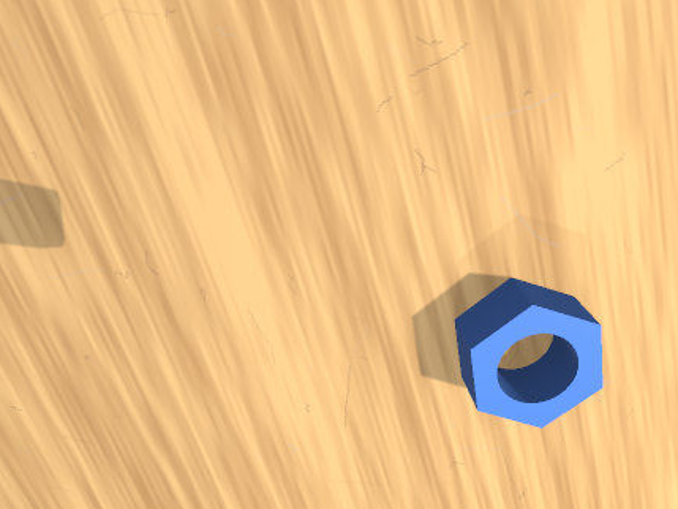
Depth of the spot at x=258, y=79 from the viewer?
19.5 cm
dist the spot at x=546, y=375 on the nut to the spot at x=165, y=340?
12.5 cm
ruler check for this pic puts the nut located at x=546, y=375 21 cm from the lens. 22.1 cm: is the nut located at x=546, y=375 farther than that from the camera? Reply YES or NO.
NO
